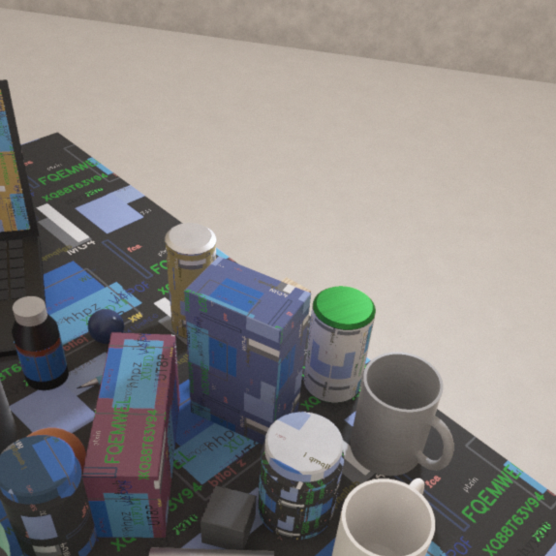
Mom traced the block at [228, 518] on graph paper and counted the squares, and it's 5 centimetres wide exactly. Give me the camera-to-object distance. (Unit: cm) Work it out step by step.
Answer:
Real size ≈ 5.0 cm, as given
Edges: (203, 513), (252, 525)
Size in the image = √((252 - 203)² + (525 - 513)²) = 50 px
Focal length ≈ 730 px
Distance from the camera = focal length · real size / size in the image = 730 · 5.0 / 50 = 73.0 cm
